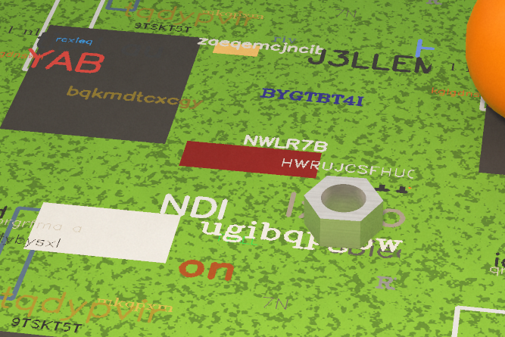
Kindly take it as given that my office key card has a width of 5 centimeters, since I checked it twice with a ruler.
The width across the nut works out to 3 centimeters.
